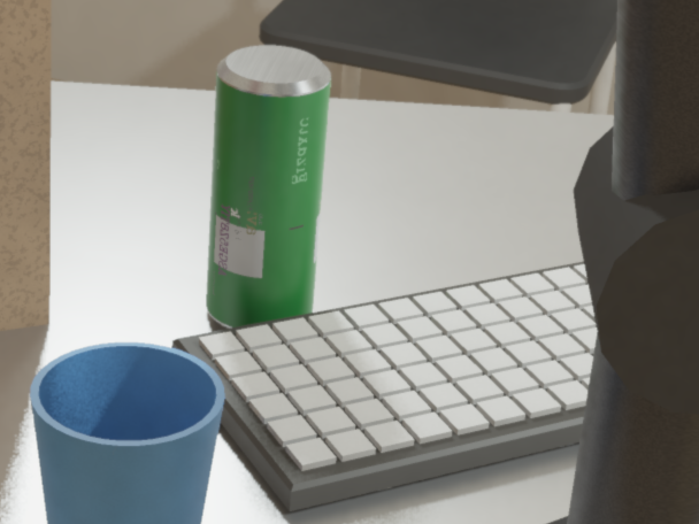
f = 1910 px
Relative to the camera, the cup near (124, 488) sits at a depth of 67.5 cm.
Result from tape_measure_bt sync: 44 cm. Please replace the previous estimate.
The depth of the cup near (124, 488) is 44 cm.
